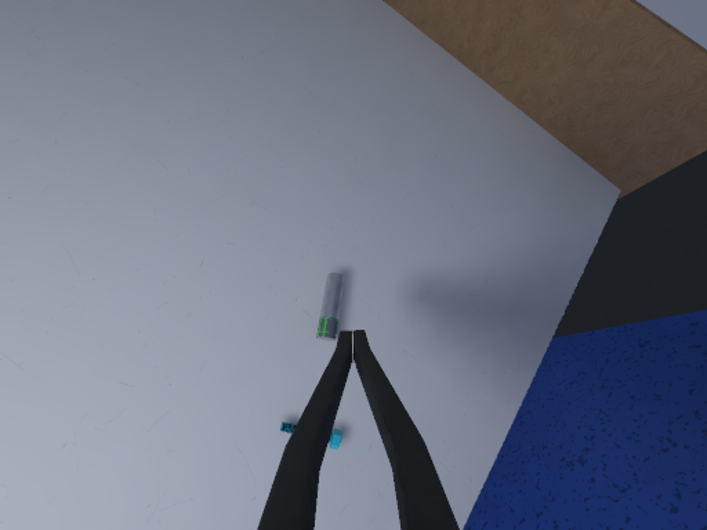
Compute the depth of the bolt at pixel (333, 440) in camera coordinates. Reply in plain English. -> The z-distance from the camera to the bolt at pixel (333, 440) is 22.7cm.
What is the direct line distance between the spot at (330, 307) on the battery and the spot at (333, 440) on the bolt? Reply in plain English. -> The 3D distance between the spot at (330, 307) on the battery and the spot at (333, 440) on the bolt comes to 11.1cm.
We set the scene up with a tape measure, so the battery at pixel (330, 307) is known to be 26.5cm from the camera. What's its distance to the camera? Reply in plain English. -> Along the camera's viewing axis, the battery at pixel (330, 307) is 26.5cm out.
